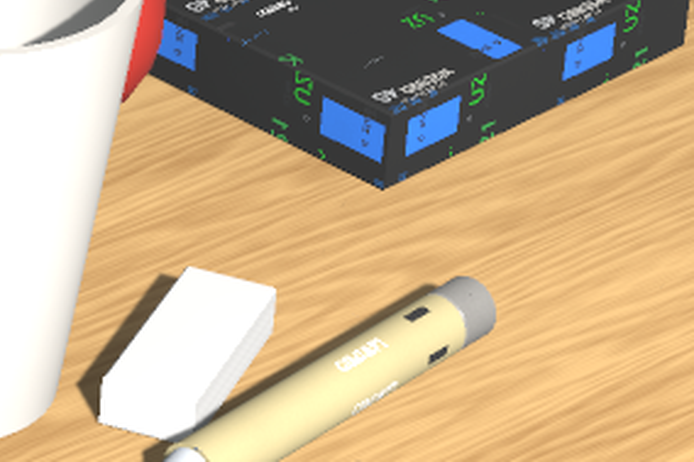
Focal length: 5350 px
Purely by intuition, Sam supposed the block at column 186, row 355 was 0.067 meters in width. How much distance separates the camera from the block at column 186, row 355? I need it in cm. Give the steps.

Physical size ~ 2.5 cm
Opposite edges: (144, 323), (230, 387)
Size in the image = sqrt((230 - 144)**2 + (387 - 323)**2) = 107 px
Distance from the camera = focal length * physical size / size in the image = 5350 * 2.5 / 107 = 125.0 cm
